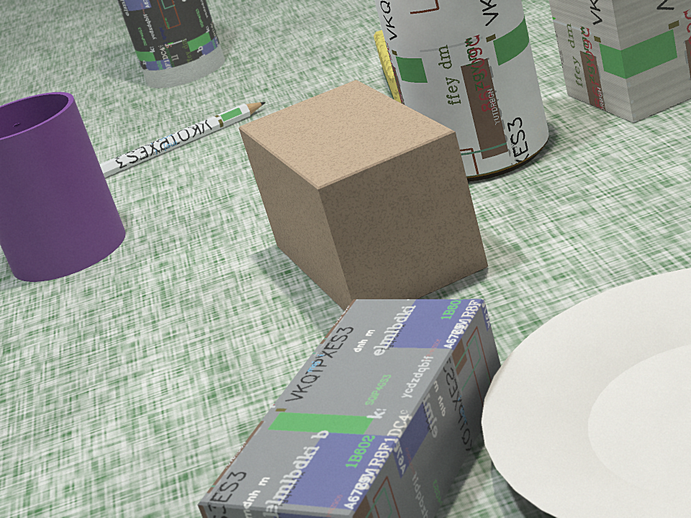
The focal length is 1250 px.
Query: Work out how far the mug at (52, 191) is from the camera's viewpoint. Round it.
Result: about 0.68 m
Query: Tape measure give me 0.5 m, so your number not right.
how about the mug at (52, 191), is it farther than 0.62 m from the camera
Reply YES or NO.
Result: NO
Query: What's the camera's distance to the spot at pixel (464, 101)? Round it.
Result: about 0.47 m
